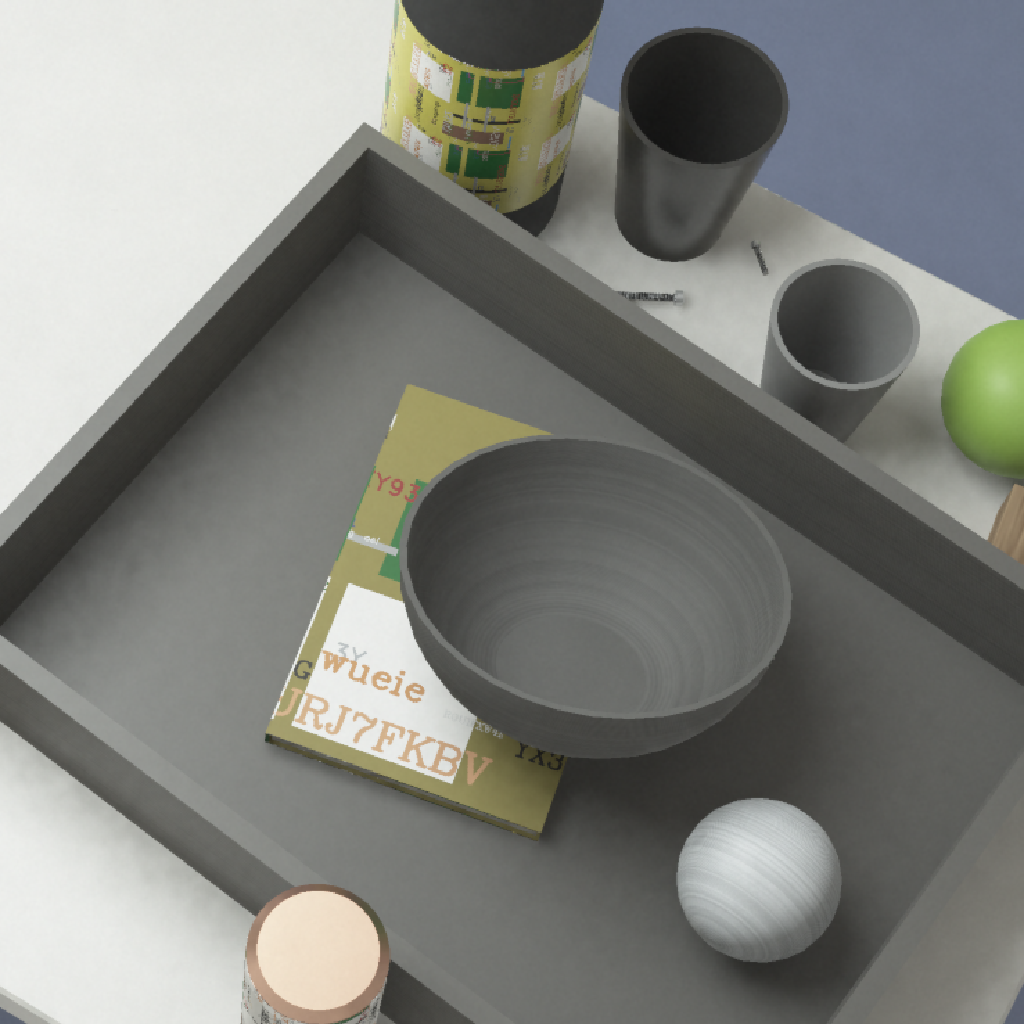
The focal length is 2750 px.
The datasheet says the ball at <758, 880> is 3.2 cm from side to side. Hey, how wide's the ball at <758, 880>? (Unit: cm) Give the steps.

True size = 3.2 cm (given)
There's nothing to calculate: the width is 3.2 cm.
